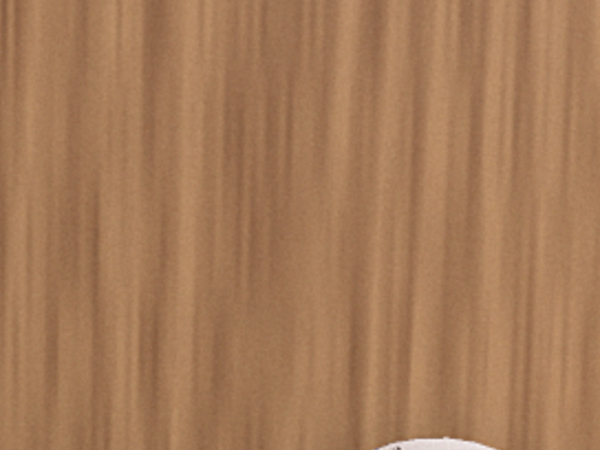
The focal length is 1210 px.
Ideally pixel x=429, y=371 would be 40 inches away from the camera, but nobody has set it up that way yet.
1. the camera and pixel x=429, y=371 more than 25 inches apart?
no
